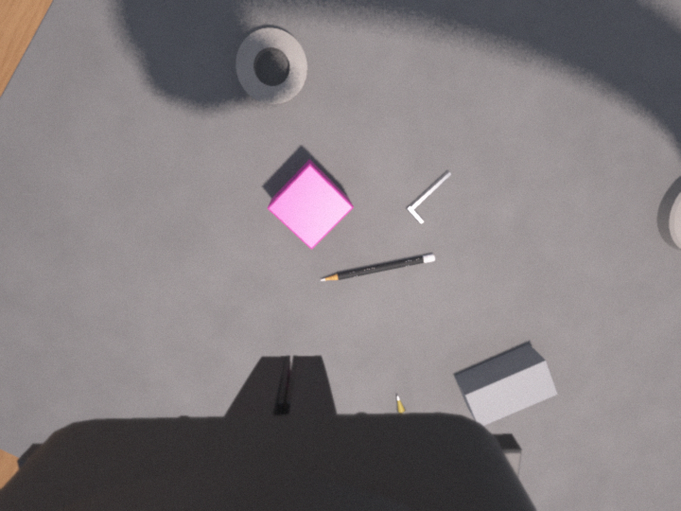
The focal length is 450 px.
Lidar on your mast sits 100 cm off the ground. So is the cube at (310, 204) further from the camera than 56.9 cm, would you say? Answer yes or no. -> No
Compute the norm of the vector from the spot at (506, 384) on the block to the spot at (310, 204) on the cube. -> The vector from the spot at (506, 384) on the block to the spot at (310, 204) on the cube has a length of 28.8 cm.
